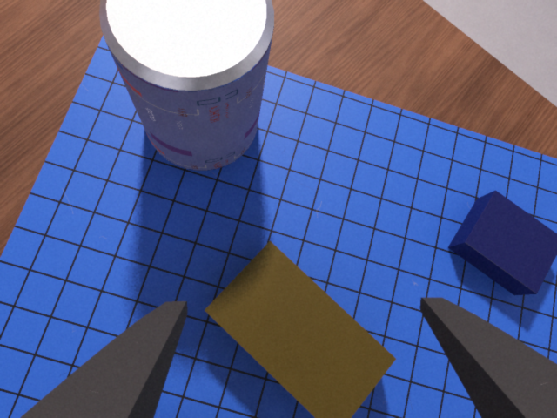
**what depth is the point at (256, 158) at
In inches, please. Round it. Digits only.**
11

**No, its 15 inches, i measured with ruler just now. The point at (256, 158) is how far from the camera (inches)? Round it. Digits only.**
15

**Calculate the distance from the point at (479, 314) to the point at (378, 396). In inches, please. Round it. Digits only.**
4

